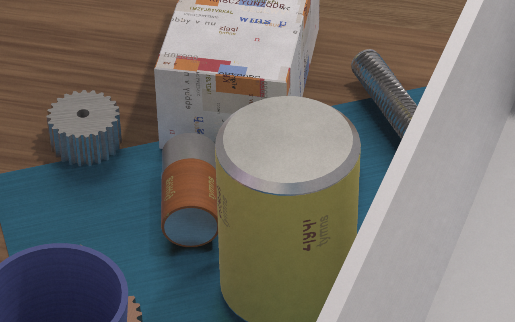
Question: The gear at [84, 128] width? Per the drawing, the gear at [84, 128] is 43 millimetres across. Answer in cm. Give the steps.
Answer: Real size ≈ 4.3 cm (as stated)
No estimate is needed, so the answer is 4.3 cm.
